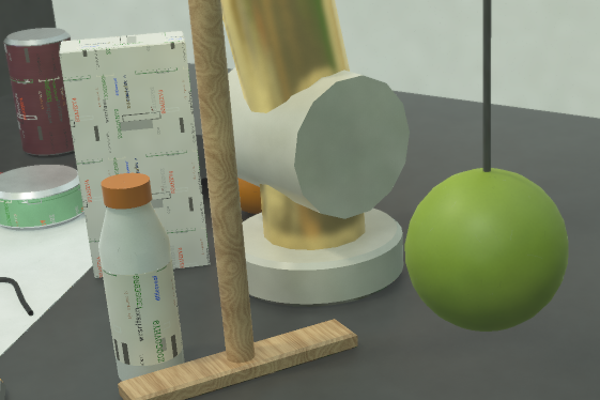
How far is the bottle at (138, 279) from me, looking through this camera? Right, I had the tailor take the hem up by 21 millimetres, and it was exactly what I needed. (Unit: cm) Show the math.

Physical size ≈ 12.9 cm
Edges: (123, 173), (152, 371)
Size in the image = √((152 − 123)² + (371 − 173)²) = 200 px
Focal length ≈ 1180 px
Distance from the camera = focal length × physical size ÷ size in the image = 1180 × 12.9 ÷ 200 = 76.1 cm
